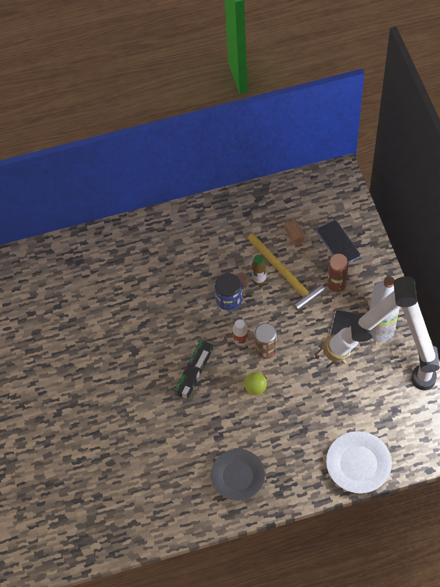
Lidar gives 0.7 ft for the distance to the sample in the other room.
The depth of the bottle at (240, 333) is 11.6 ft.
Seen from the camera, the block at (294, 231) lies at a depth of 12.3 ft.
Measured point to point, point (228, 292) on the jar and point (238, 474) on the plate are 1.9 ft apart.
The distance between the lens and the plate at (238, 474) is 11.1 ft.
